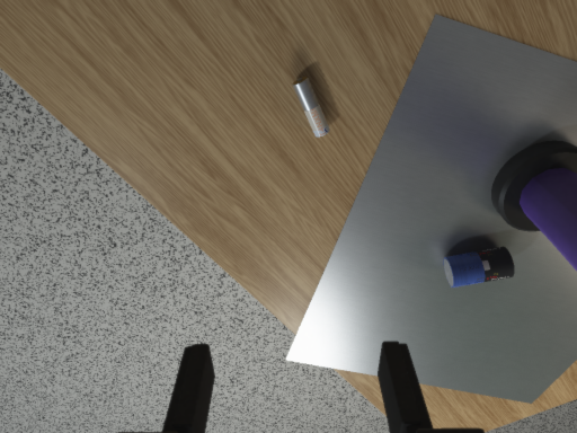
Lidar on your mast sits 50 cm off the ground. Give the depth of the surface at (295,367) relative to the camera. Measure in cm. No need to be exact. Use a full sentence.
In camera coordinates, the surface at (295,367) has a depth of 155 cm.

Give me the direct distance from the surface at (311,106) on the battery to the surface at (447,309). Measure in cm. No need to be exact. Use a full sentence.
The straight-line distance between the surface at (311,106) on the battery and the surface at (447,309) is 31 cm.

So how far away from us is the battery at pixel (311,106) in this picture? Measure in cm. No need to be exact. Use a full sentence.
The camera sees the battery at pixel (311,106) at a depth of 34 cm.

